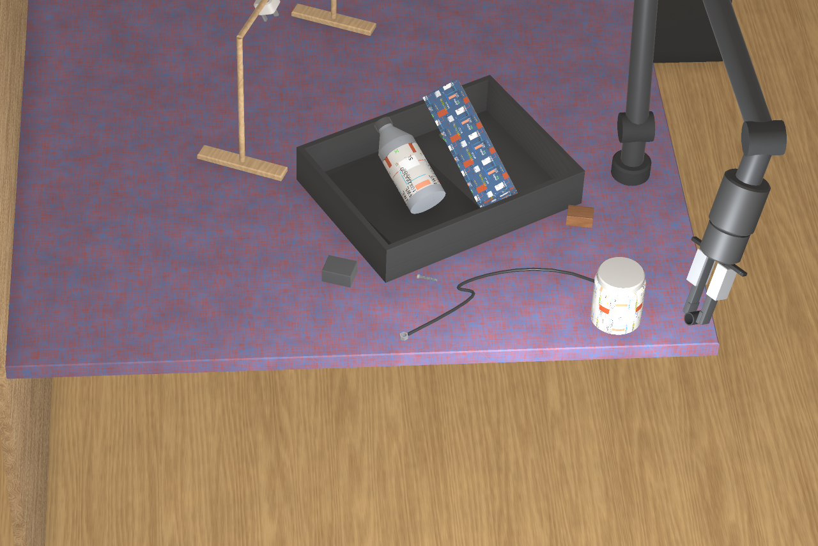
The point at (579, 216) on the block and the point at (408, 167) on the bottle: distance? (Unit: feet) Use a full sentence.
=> Measured in 3D, the distance from the point at (579, 216) on the block to the point at (408, 167) on the bottle is 1 foot.
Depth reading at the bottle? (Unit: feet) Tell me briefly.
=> The depth of the bottle is 13.4 feet.
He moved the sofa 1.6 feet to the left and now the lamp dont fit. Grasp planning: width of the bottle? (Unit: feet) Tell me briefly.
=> Edge to edge, the bottle spans 0.2 feet.
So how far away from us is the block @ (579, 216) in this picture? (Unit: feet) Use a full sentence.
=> Along the camera's viewing axis, the block @ (579, 216) is 13.6 feet out.
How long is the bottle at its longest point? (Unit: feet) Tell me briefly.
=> Along its longest axis, the bottle measures 0.6 feet.
